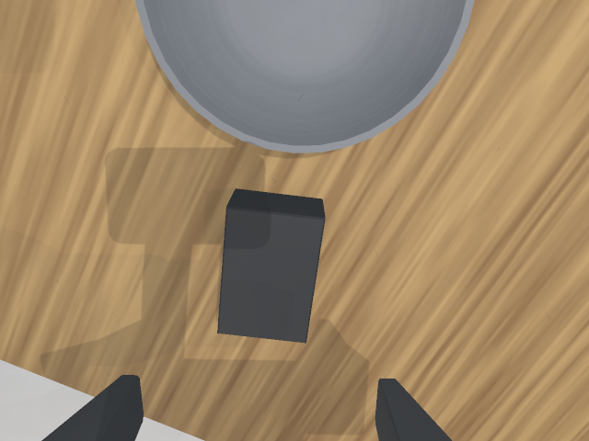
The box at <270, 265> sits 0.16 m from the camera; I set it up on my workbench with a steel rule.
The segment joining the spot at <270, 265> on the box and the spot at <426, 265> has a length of 0.069 m.
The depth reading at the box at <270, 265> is 0.16 m.
